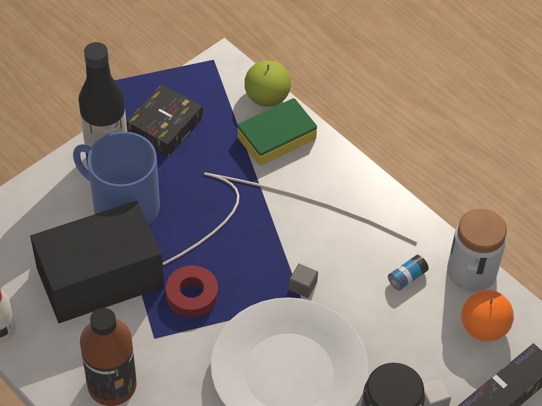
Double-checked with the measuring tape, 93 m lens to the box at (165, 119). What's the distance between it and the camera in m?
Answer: Roughly 2 m. The 93 m figure must have the wrong number or unit.
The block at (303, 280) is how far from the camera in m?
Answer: It's roughly 1.85 m from the lens.
